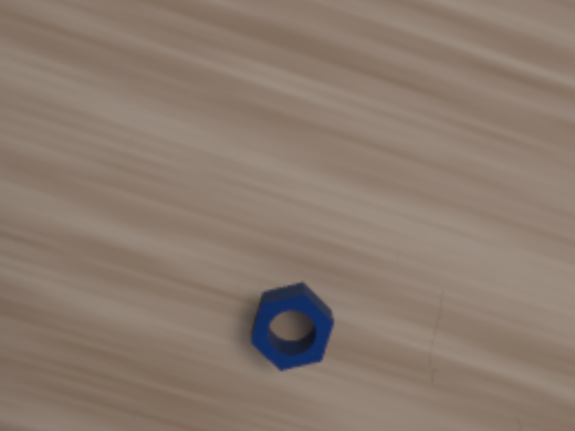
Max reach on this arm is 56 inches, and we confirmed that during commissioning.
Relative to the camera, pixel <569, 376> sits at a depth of 9.3 inches.
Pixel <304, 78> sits 8.5 inches from the camera.
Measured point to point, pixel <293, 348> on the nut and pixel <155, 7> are 3.6 inches apart.
